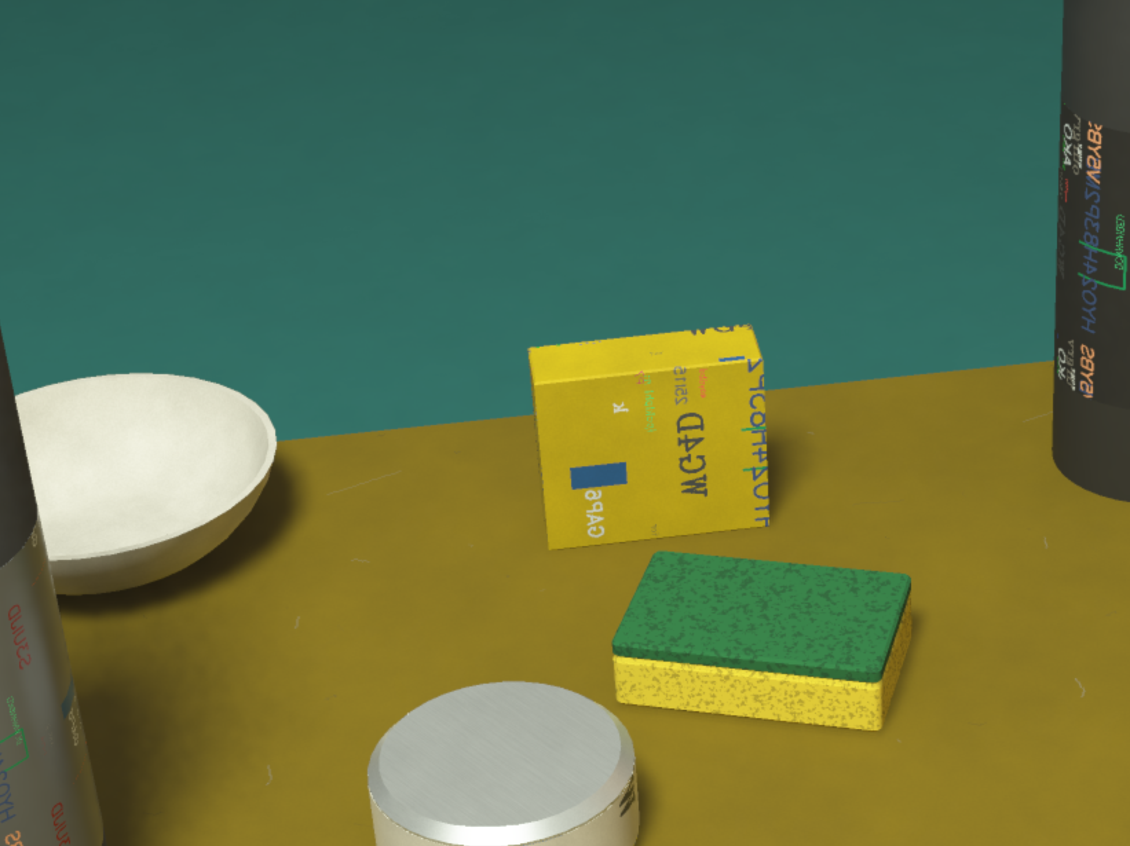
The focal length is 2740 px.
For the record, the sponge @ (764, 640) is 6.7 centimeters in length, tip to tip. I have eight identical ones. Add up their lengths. 53.6 centimeters.
